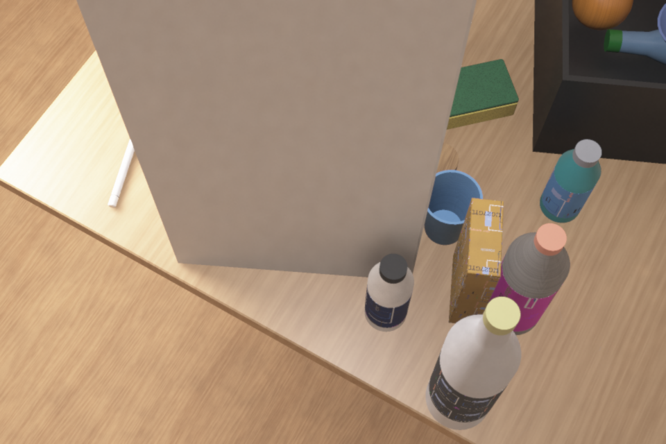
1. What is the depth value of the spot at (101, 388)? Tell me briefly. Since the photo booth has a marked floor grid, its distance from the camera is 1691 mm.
That's given as 1691 mm.
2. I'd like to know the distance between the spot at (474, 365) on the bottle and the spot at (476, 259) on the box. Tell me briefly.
I get 138 mm.
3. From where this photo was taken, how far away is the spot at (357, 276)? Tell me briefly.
That's 1141 mm.
